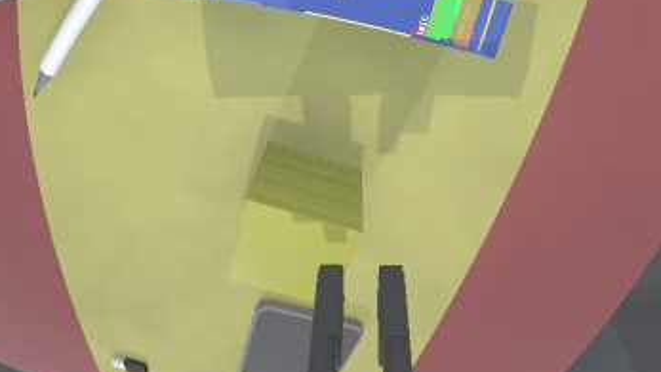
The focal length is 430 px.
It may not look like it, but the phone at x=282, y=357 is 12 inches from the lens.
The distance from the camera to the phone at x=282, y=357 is 12 inches.
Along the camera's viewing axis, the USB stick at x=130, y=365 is 13 inches out.
